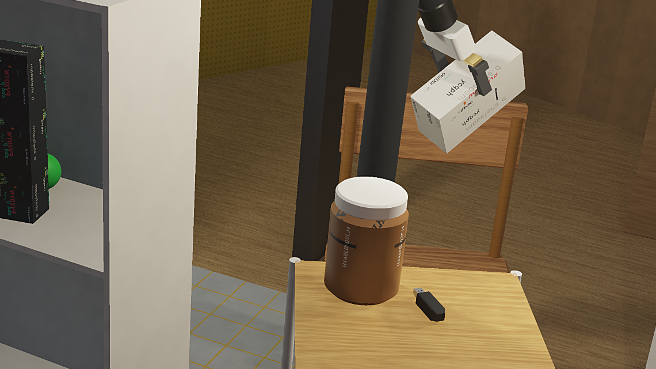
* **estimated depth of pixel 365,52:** 5.553 m.
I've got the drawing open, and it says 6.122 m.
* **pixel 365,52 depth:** 6.122 m.
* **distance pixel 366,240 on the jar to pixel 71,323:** 0.572 m.
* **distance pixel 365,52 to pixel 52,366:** 4.861 m.
